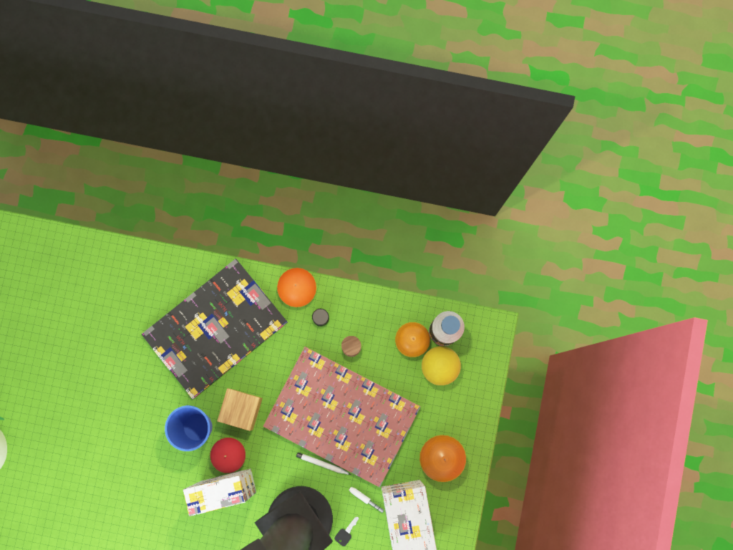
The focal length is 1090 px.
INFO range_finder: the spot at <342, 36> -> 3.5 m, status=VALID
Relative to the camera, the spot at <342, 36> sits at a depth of 3.5 m.
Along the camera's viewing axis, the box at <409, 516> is 2.05 m out.
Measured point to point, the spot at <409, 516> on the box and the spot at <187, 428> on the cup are 0.51 m apart.
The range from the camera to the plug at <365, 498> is 2.23 m.
